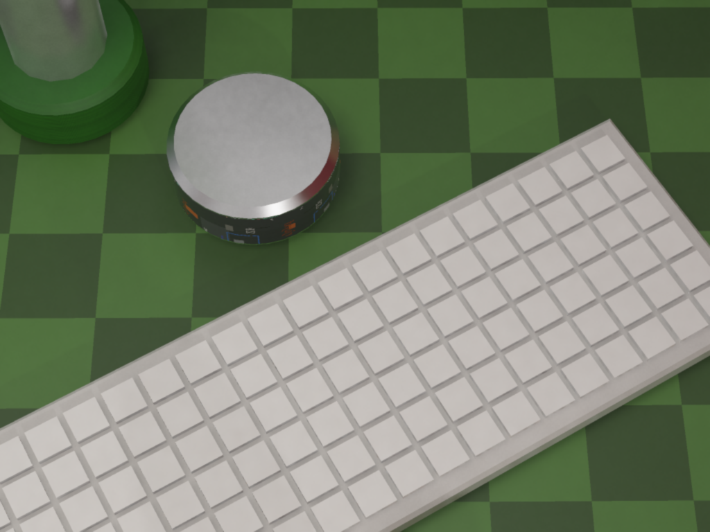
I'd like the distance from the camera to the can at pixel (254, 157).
665 millimeters
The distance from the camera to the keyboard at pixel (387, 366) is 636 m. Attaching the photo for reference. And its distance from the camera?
It looks closer to 636 millimeters, so I'd double-check that 636 m.
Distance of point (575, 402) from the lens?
631 millimeters
